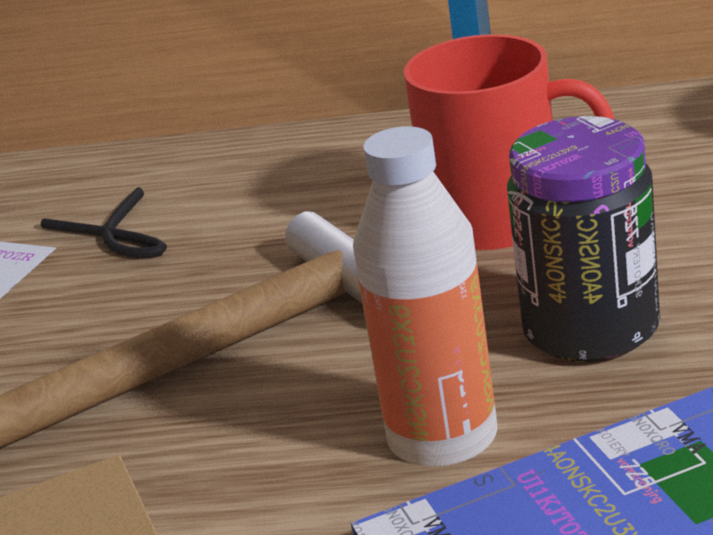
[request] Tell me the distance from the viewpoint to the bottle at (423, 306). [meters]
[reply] 0.658 m
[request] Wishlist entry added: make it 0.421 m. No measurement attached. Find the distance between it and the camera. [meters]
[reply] 0.658 m
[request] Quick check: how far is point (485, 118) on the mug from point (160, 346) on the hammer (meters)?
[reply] 0.217 m
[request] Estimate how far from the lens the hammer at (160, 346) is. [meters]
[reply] 0.792 m
